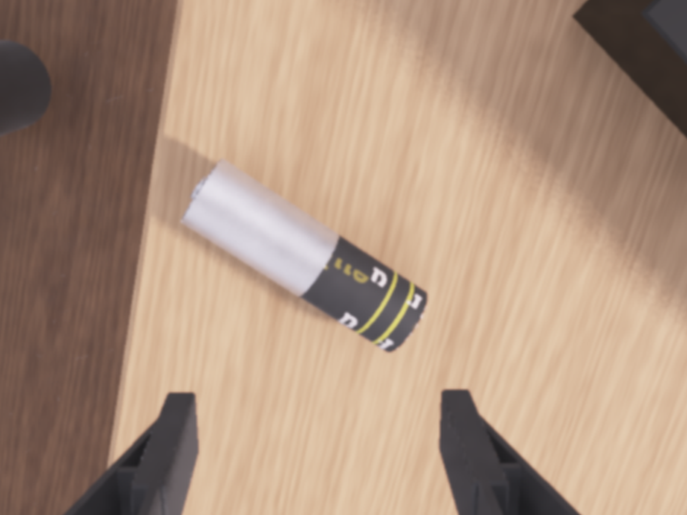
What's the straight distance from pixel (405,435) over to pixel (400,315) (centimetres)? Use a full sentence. The vector from pixel (405,435) to pixel (400,315) has a length of 5.3 centimetres.
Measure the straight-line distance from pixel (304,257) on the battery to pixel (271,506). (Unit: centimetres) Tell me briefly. Pixel (304,257) on the battery and pixel (271,506) are 9.4 centimetres apart.
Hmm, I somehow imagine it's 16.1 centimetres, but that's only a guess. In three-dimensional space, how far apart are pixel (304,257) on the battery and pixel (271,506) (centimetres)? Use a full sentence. Going straight from pixel (304,257) on the battery to pixel (271,506) covers 9.4 centimetres.
